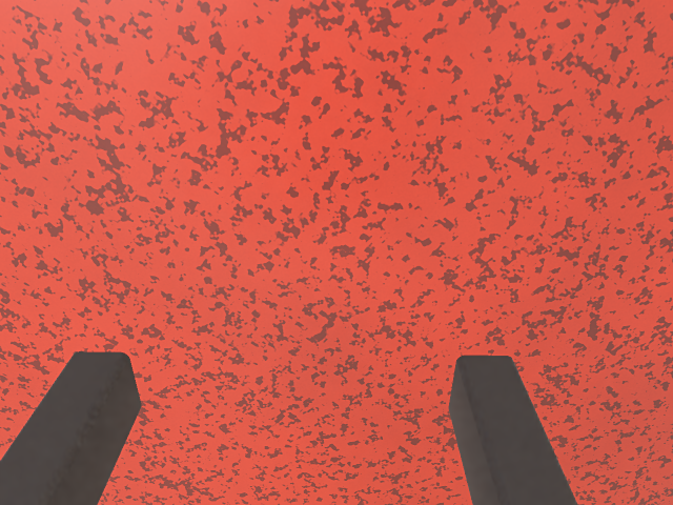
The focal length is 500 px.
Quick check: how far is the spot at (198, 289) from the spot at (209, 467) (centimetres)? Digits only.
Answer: 9.9
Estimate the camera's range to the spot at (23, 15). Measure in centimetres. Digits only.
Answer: 14.5
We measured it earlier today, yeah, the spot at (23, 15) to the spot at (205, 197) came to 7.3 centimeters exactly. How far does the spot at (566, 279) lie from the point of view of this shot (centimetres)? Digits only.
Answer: 19
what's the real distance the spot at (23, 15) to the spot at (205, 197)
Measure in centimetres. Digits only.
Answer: 7.3
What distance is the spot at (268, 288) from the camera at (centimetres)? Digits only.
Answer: 19
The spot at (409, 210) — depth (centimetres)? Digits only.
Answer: 17.6
